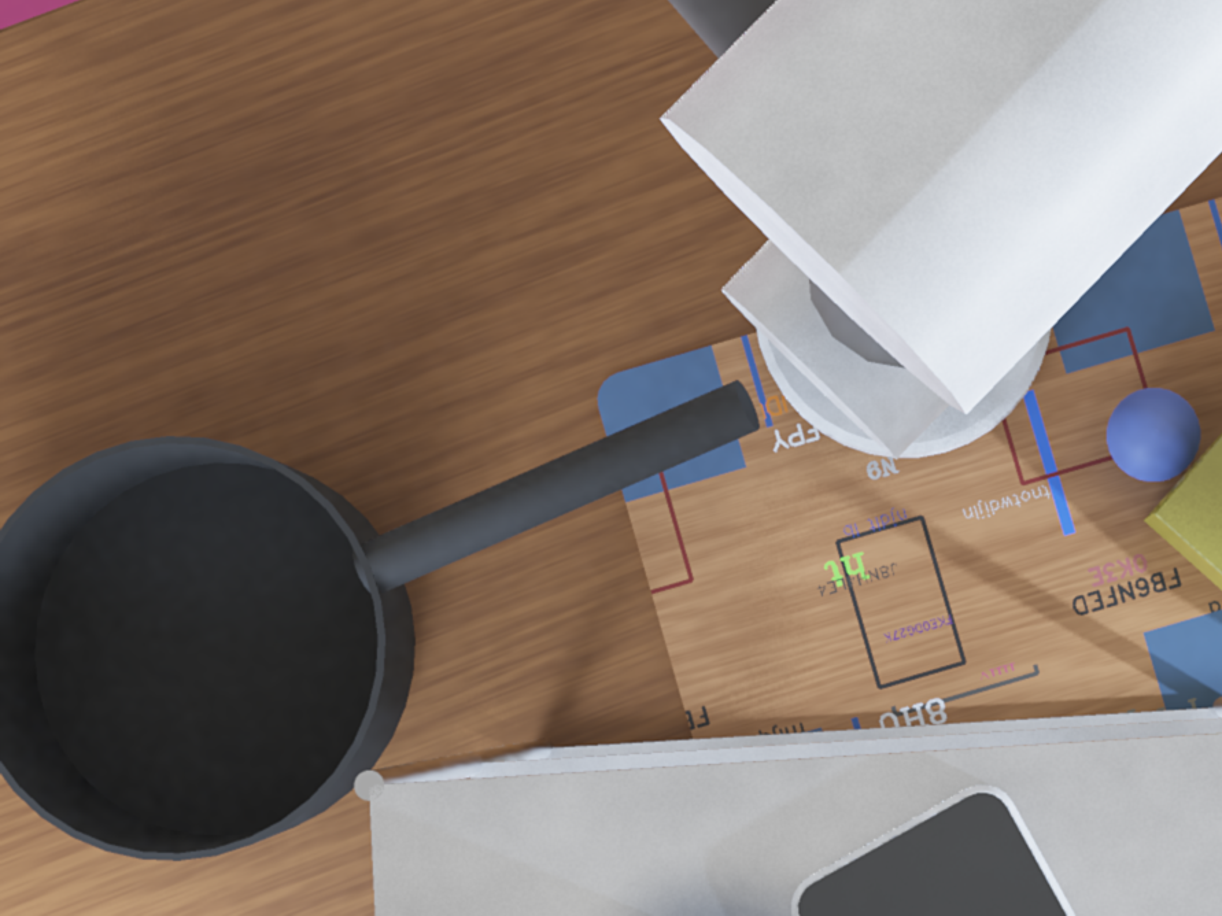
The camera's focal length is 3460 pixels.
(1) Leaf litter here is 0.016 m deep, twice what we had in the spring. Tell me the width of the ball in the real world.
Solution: 0.04 m.
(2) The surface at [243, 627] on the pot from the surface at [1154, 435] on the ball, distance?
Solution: 0.4 m.
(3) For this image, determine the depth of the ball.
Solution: 1.45 m.
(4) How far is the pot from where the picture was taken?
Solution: 1.48 m.
